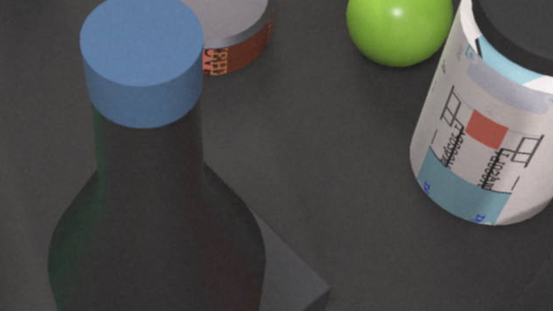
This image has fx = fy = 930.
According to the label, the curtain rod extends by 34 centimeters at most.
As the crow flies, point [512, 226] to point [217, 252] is 31 centimeters.
